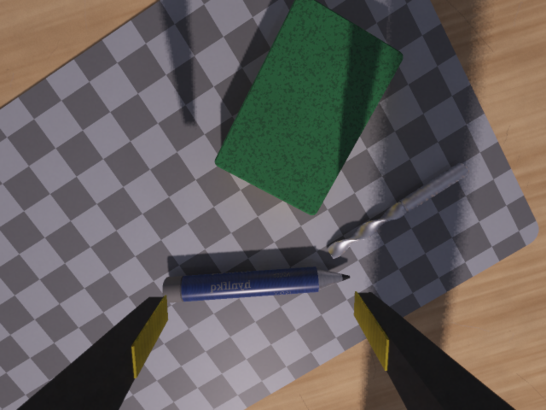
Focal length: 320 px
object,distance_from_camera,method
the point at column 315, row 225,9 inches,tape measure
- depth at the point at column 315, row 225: 9 inches
